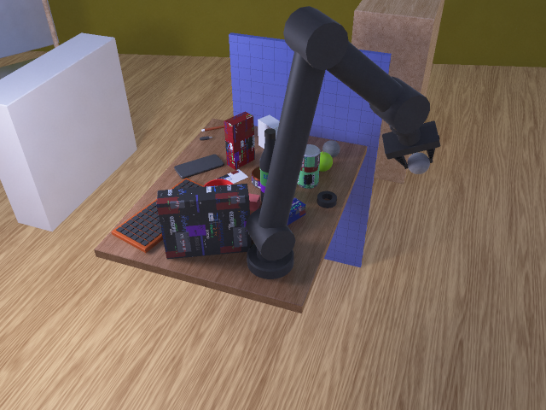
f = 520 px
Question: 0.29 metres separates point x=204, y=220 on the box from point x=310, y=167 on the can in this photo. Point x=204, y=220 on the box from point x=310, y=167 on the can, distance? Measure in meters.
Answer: 0.29 metres

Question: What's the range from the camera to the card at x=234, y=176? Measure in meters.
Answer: 1.19 metres

